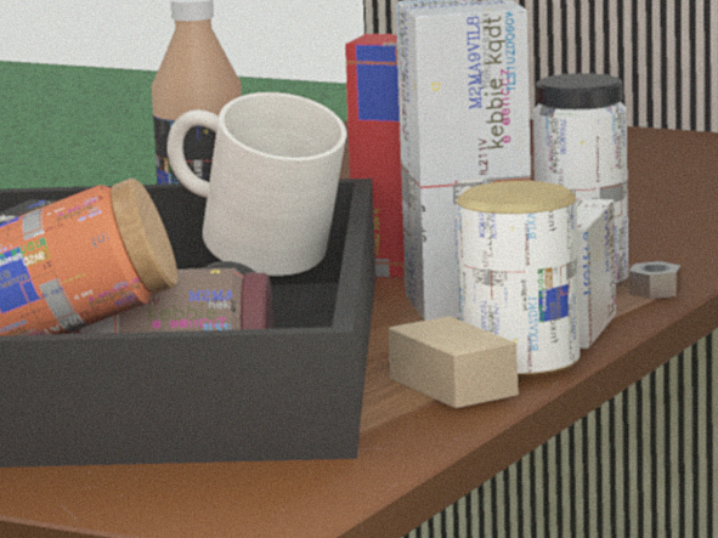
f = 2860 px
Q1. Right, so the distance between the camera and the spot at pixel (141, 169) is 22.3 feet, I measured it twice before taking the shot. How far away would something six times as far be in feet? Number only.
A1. 133.8

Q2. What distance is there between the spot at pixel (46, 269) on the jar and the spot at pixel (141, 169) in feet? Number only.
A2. 16.4

